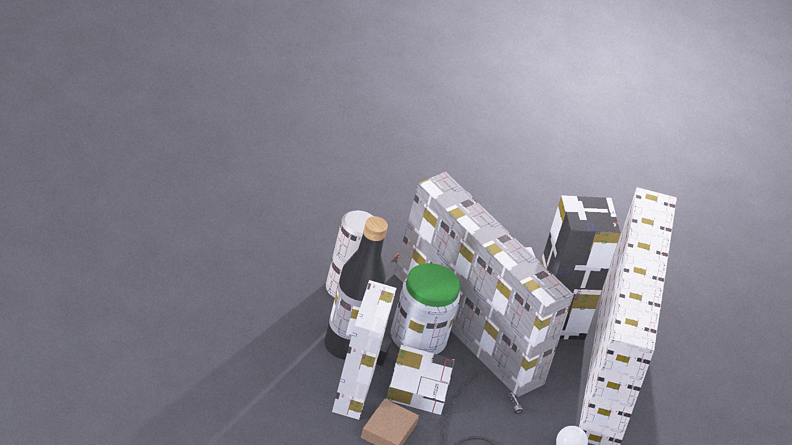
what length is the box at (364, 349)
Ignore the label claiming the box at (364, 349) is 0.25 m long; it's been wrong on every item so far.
0.19 m
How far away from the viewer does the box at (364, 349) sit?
3.87 m
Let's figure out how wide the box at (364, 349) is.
0.04 m
